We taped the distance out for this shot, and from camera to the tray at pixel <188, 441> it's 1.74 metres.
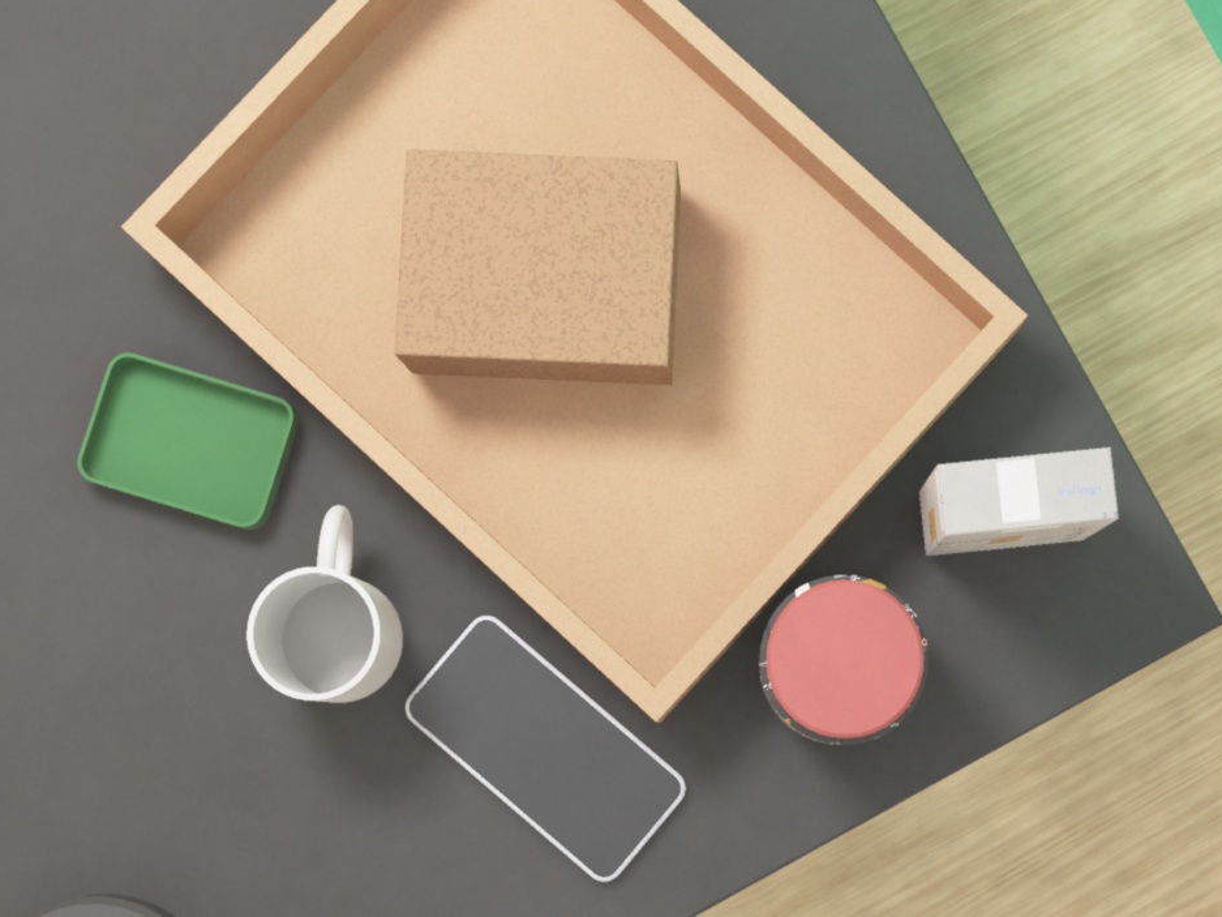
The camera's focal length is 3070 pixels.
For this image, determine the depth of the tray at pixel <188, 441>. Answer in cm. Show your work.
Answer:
Distance from the camera = 174.0 cm (given)
Answer: 174.0 cm
